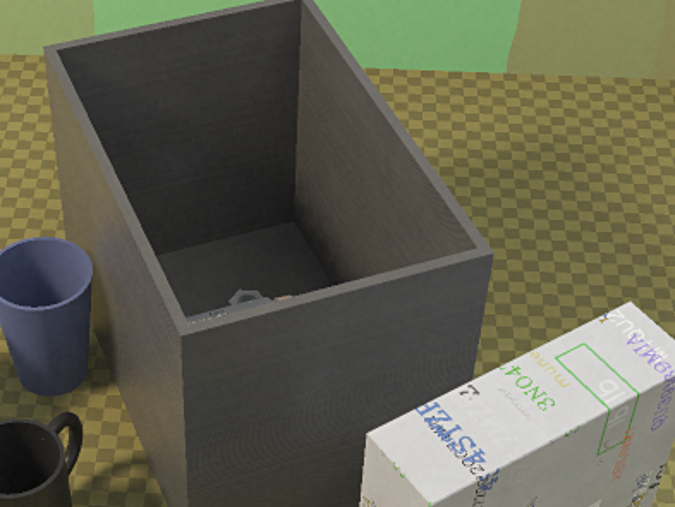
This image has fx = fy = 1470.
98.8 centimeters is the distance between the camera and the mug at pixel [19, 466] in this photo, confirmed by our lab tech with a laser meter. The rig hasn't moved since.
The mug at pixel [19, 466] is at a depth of 98.8 centimeters.
